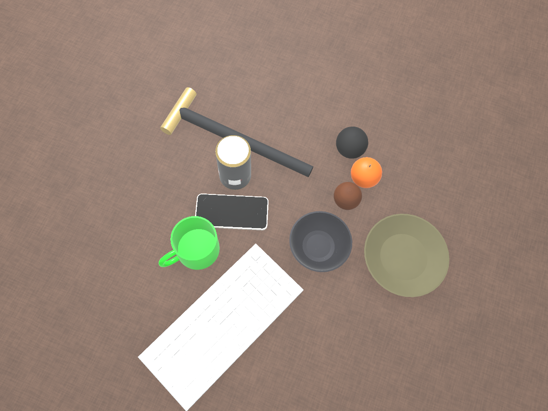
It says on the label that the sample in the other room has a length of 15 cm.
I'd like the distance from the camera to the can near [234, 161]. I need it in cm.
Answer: 91.5 centimeters, roughly.
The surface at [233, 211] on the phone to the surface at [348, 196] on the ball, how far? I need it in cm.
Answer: I get 23.1 centimeters.
